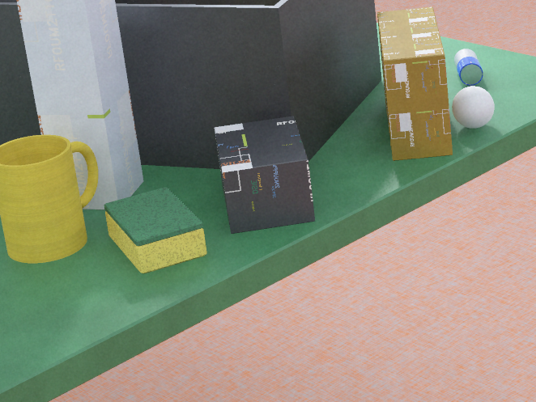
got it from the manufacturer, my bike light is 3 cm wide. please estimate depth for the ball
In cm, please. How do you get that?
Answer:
True span ~ 4.2 cm
Edge pixels: (452, 107), (494, 107)
Apparent span = 494 - 452 = 42 px
Focal length ~ 1510 px
Distance = focal length * true span / apparent span = 1510 * 4.2 / 42 = 151.0 cm
